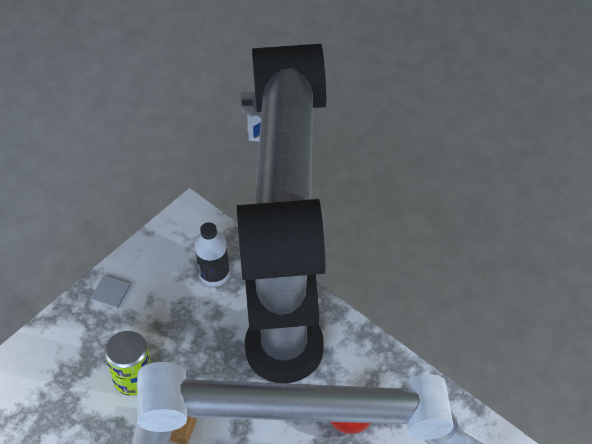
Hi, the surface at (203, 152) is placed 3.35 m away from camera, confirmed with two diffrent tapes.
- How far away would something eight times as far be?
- It works out to 26.8 m.
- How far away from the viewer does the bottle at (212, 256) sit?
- 2.16 m.
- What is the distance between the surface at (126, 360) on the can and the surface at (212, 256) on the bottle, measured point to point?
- 0.26 m
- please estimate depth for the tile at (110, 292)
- That's 2.23 m.
